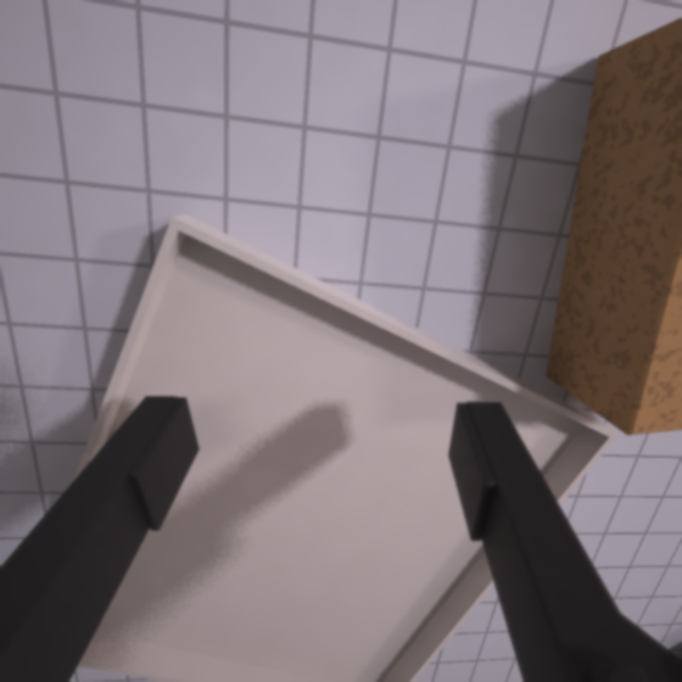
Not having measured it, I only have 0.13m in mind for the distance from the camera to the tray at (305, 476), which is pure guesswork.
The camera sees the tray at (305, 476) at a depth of 0.161m.
